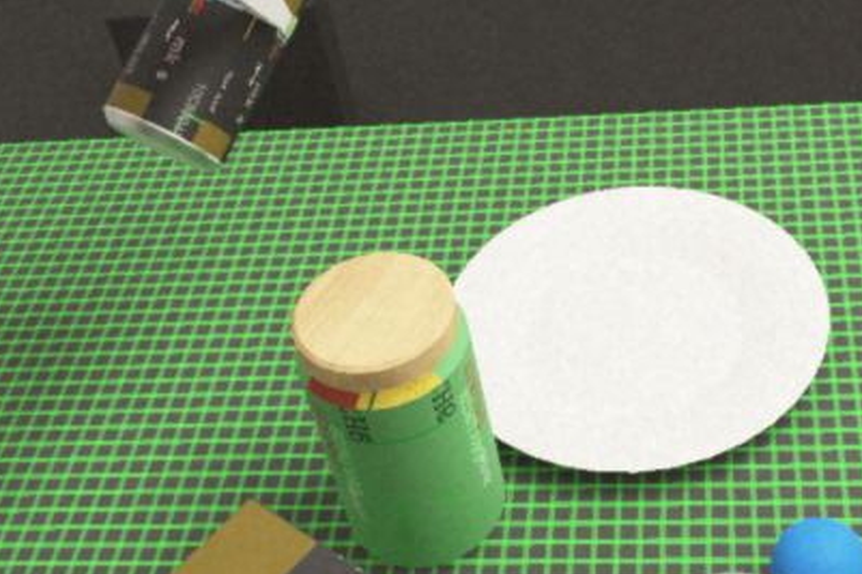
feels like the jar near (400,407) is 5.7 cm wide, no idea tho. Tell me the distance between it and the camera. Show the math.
Actual size ≈ 6.8 cm
Edges: (318, 430), (483, 389)
Apparent size = √((483 − 318)² + (430 − 389)²) = 170 px
Focal length ≈ 1440 px
Depth = focal length × actual size / apparent size = 1440 × 6.8 / 170 = 57.6 cm
